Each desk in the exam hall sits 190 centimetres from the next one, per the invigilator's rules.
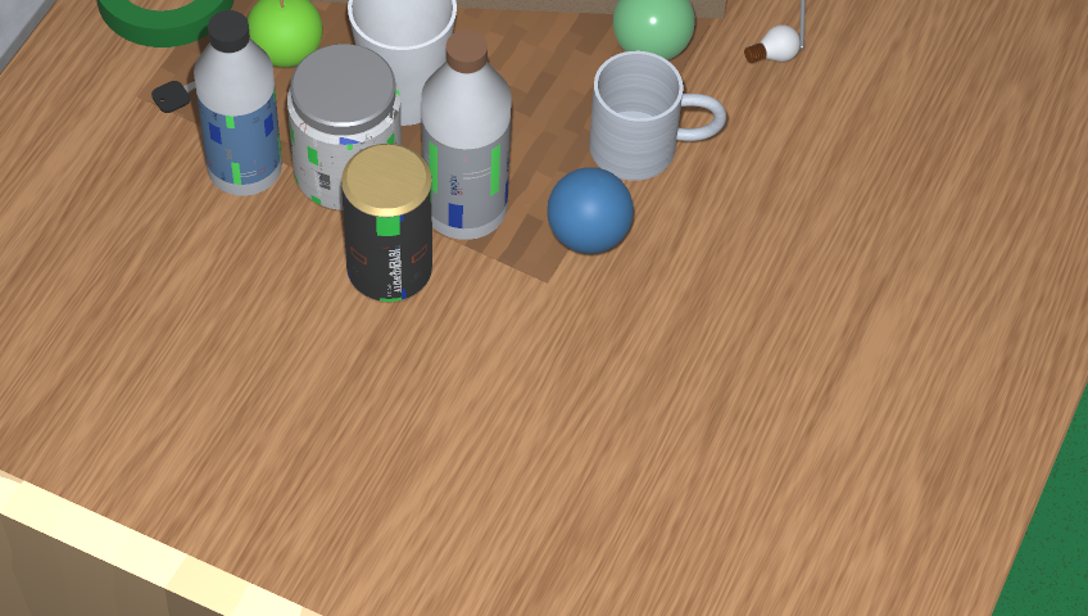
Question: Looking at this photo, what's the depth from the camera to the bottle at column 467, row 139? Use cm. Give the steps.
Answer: Physical size ≈ 6.5 cm
Edges: (422, 134), (510, 134)
Apparent size = 510 − 422 = 88 px
Focal length ≈ 2460 px
Depth = focal length × physical size / apparent size = 2460 × 6.5 / 88 = 181.7 cm
